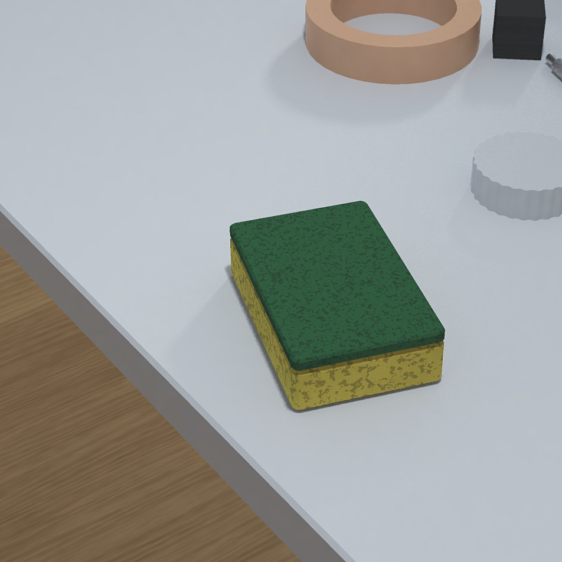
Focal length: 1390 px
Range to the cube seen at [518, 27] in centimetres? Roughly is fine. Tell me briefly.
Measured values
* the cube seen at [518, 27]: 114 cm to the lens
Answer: From what you told me, 114 cm.
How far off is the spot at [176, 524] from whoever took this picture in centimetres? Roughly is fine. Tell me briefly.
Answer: The camera is 215 cm from the spot at [176, 524].
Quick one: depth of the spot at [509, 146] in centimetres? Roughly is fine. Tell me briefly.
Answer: 100 cm from the camera.
